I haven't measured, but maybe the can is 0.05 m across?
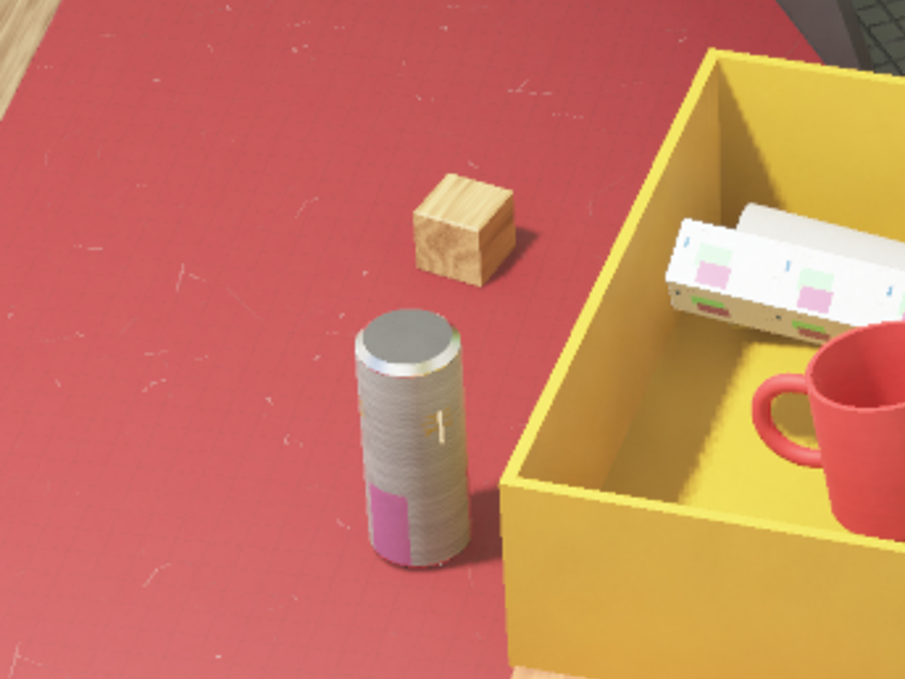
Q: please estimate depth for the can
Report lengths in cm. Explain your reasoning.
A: Real span ≈ 5.0 cm
Edges: (363, 441), (463, 435)
Span in the image = √((463 − 363)² + (441 − 435)²) = 100 px
Focal length ≈ 4710 px
Depth = focal length × real span / span in the image = 4710 × 5.0 / 100 = 235.5 cm
